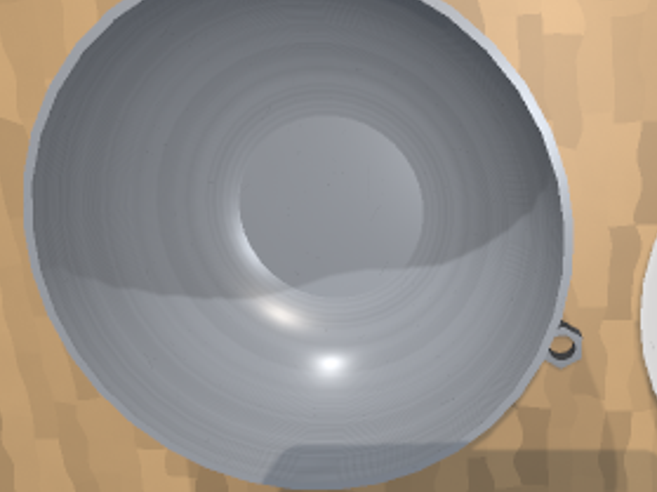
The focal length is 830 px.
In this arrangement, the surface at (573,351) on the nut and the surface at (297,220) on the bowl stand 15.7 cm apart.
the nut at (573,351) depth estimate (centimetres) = 41.3
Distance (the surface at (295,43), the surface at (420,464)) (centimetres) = 19.8
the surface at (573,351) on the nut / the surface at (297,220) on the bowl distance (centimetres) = 15.7
